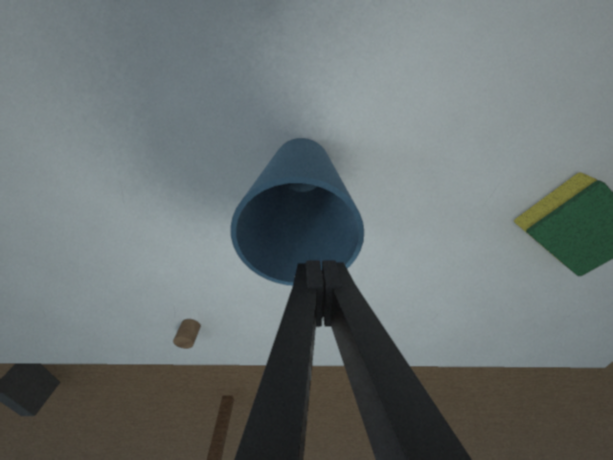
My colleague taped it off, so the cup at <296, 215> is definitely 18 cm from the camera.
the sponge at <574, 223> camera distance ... 19.9 cm.
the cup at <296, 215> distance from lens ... 18 cm.
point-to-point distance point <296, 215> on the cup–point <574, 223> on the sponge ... 21.3 cm.
